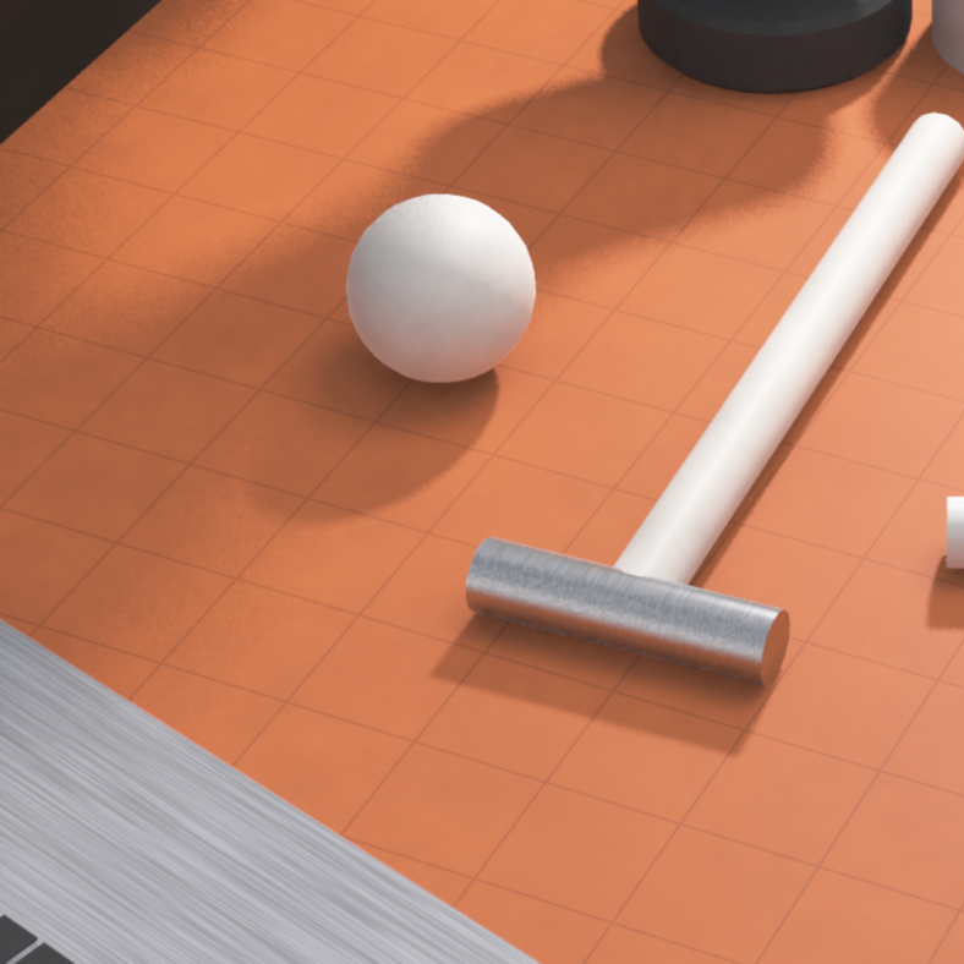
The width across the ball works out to 0.07 m.
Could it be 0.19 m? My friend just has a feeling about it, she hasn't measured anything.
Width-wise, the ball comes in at 0.07 m.
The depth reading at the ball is 1.39 m.
